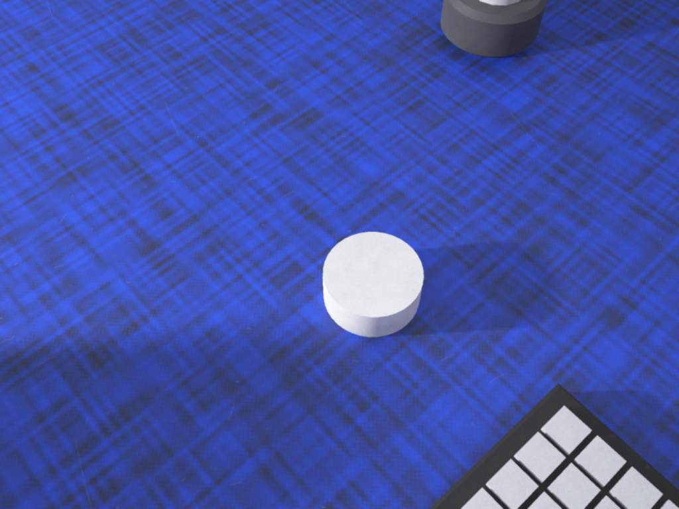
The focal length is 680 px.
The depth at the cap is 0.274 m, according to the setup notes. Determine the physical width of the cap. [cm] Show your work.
Distance = 27.4 cm, as given
Edge pixels: (323, 284), (422, 284)
Size in pixels = 422 - 323 = 99 px
True size = distance * size in pixels / focal length = 27.4 * 99 / 680 = 4.0 cm
